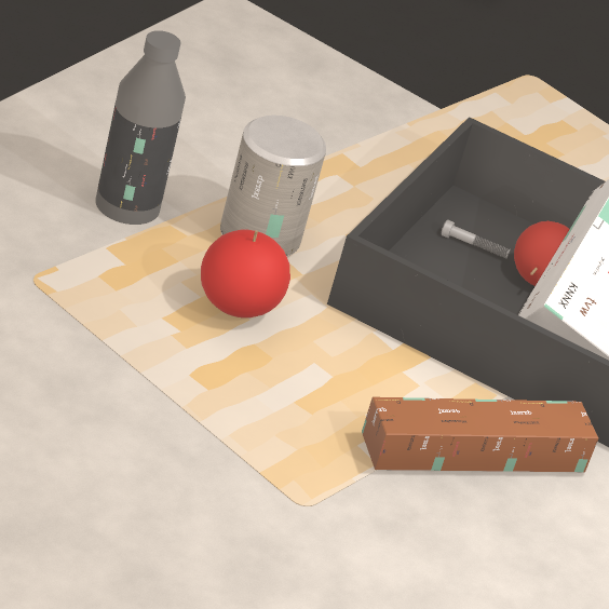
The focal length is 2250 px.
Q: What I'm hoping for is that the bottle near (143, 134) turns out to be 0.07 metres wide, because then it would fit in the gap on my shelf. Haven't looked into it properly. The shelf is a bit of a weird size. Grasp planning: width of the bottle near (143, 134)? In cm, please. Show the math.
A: Distance ≈ 194.0 cm
Endpoints: (111, 120), (176, 134)
Span in pixels = √((176 - 111)² + (134 - 120)²) = 66 px
True span = distance · span in pixels / focal length = 194.0 · 66 / 2250 = 5.7 cm
